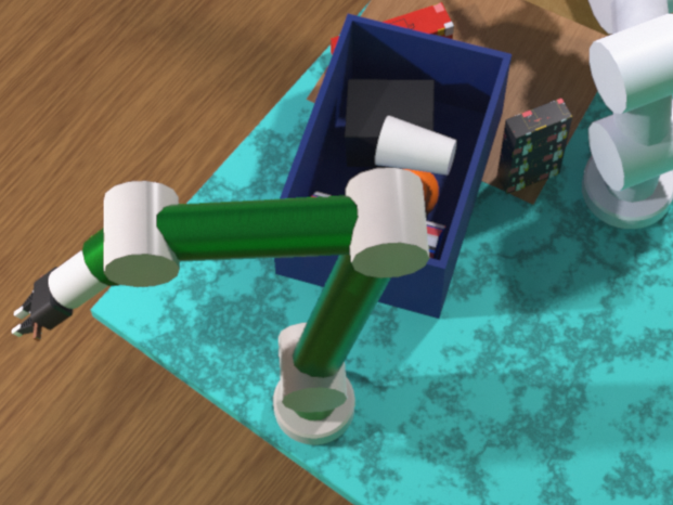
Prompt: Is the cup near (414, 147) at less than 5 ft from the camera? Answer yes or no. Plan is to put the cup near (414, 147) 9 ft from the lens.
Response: no

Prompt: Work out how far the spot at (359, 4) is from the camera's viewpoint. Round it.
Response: approximately 12 ft

